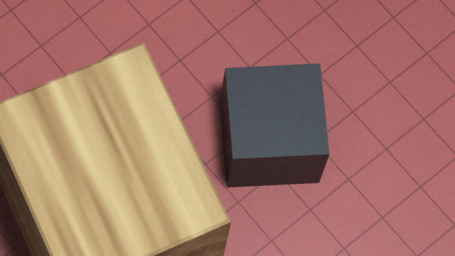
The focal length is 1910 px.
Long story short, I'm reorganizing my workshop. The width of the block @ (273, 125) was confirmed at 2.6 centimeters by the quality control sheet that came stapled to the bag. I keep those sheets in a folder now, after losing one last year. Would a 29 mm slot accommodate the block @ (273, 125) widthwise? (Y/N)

Y

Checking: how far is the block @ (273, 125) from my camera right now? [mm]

452 mm

